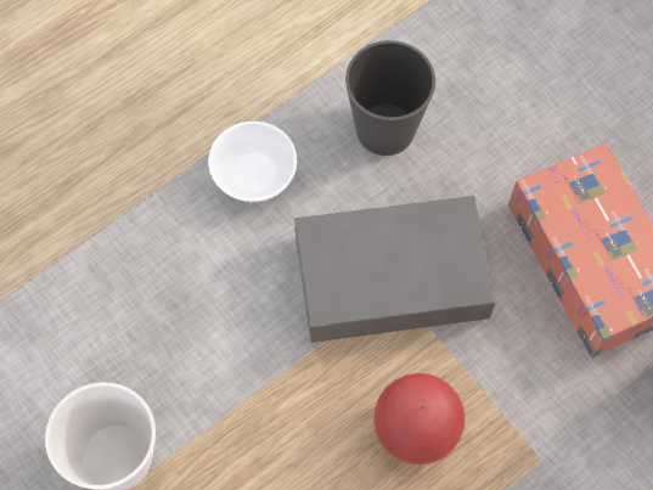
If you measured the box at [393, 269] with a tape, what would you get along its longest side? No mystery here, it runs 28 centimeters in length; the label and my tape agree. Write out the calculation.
Actual size ≈ 28.0 cm, as given
Answer: 28.0 cm
